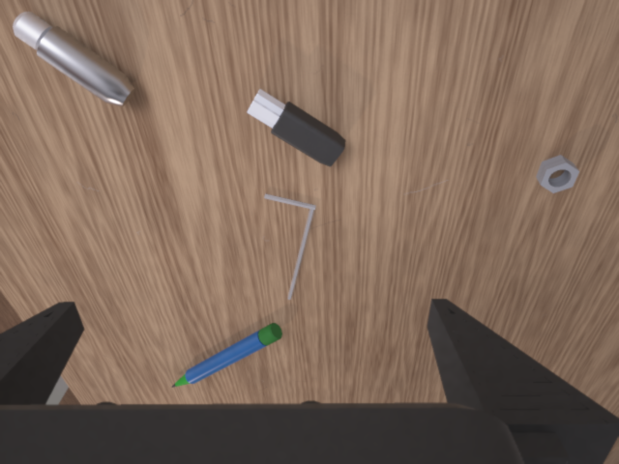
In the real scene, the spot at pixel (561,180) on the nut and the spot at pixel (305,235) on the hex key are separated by 14.6 cm, point to point.
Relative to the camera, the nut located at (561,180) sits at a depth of 22.8 cm.
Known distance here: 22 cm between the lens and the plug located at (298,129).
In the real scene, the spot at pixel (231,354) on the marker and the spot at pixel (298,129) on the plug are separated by 21.2 cm, point to point.
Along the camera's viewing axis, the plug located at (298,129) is 22 cm out.
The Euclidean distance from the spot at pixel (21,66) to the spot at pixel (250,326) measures 22.9 cm.
